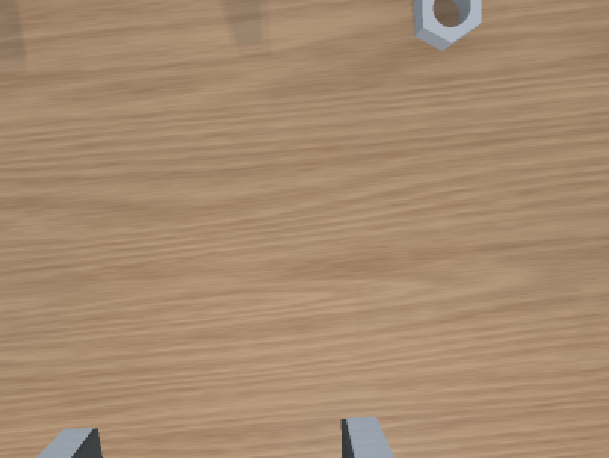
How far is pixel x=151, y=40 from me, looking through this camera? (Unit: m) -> 0.17
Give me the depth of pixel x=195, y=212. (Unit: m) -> 0.18
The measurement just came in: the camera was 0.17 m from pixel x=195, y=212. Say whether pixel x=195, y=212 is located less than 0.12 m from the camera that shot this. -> nope
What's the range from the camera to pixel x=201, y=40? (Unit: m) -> 0.16
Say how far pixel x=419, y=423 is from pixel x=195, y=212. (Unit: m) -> 0.12
